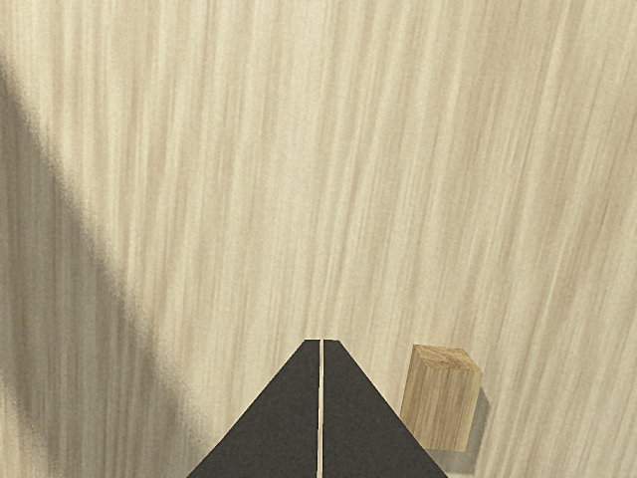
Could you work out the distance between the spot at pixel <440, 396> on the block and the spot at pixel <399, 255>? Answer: Roughly 78 millimetres.
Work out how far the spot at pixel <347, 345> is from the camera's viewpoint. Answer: Roughly 233 millimetres.
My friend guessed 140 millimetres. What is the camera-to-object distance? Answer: Roughly 233 millimetres.
